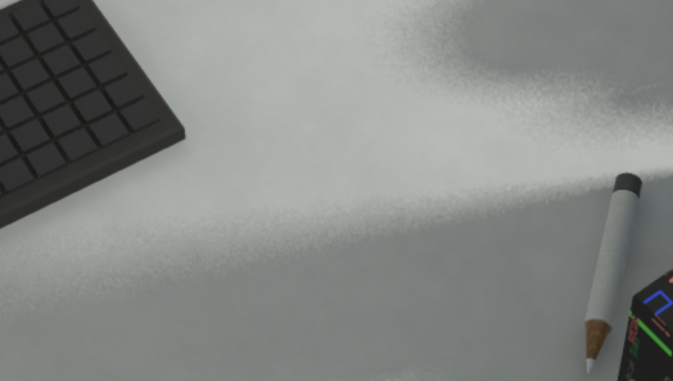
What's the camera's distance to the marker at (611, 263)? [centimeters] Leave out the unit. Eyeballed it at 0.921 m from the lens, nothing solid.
106.3
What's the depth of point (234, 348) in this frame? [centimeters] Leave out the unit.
105.4
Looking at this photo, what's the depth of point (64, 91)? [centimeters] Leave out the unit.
113.5
